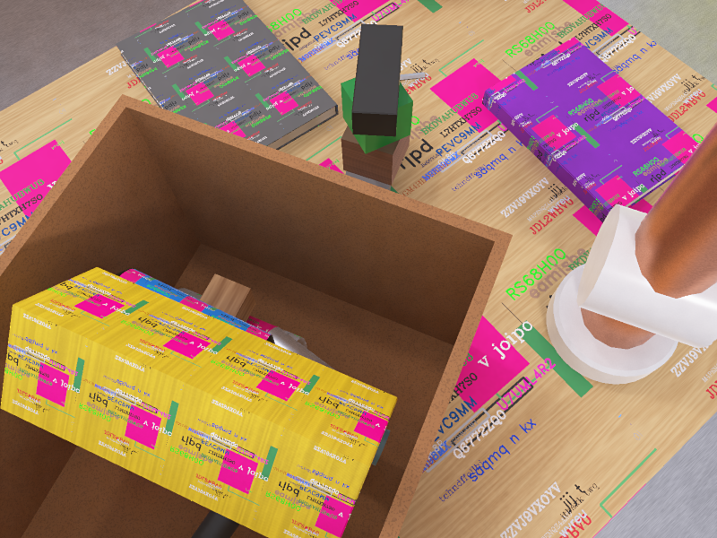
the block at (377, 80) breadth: 37 mm
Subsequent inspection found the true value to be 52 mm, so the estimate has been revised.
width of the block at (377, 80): 52 mm
